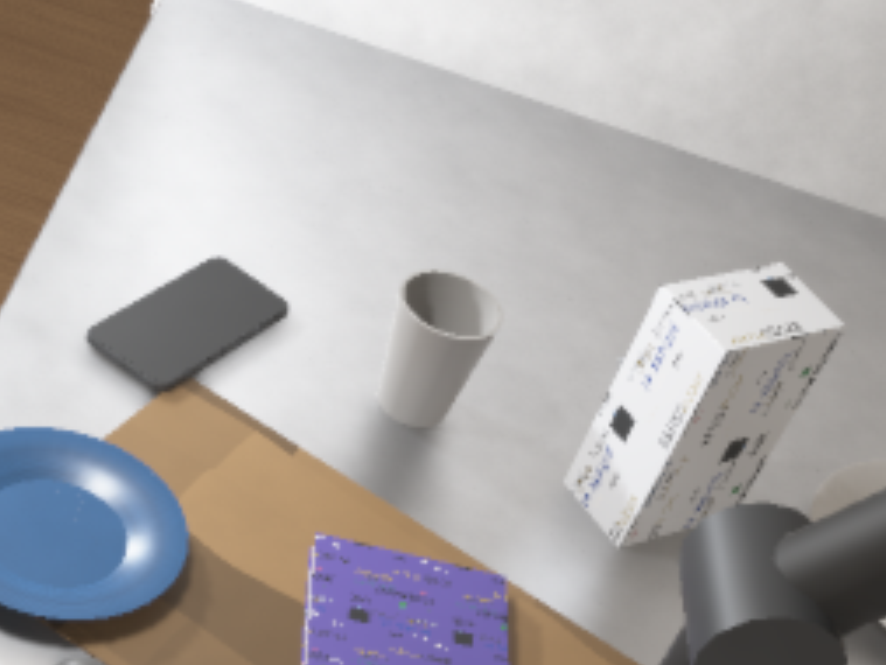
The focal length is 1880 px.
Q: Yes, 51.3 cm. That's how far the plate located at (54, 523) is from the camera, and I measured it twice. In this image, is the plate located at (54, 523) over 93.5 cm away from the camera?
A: no
